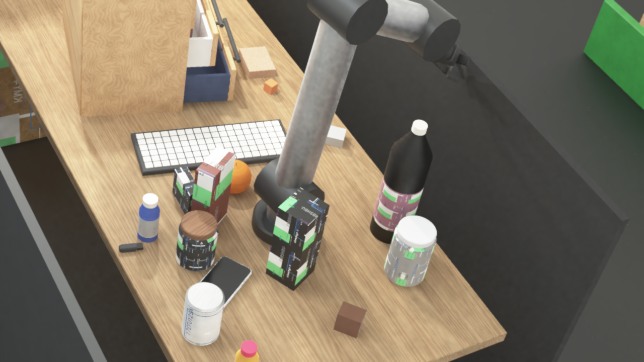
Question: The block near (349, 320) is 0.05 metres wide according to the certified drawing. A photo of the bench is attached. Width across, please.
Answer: 0.05 metres.

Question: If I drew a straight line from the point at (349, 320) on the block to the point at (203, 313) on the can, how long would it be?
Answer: 0.28 metres.

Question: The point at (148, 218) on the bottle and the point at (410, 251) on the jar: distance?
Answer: 0.5 metres.

